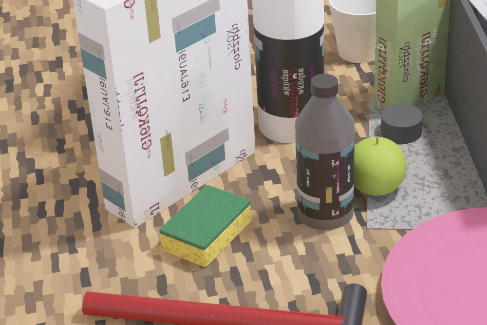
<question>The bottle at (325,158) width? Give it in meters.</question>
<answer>0.07 metres</answer>
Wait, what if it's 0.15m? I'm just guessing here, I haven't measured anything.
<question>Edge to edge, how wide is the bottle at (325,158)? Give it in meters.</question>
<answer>0.07 metres</answer>
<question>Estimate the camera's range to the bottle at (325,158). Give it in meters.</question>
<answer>1.24 metres</answer>
